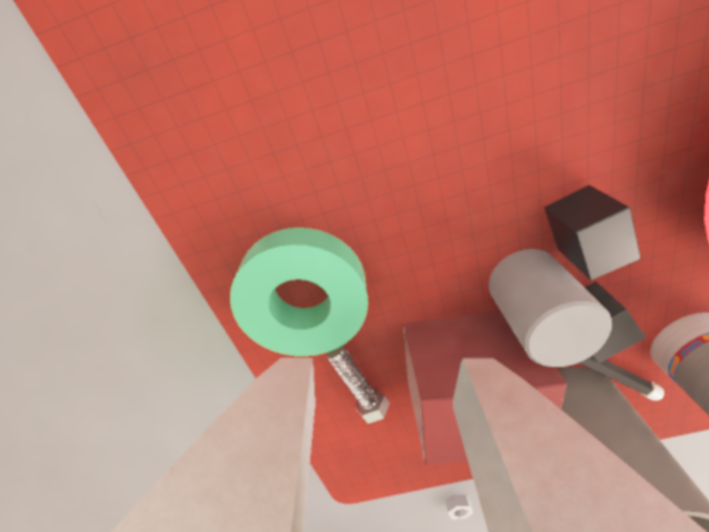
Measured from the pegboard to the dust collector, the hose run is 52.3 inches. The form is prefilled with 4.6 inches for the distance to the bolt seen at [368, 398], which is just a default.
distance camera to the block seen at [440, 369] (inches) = 7.4
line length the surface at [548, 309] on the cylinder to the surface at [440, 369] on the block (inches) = 2.3
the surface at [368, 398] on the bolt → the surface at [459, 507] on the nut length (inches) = 6.4
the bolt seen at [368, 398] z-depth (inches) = 9.2
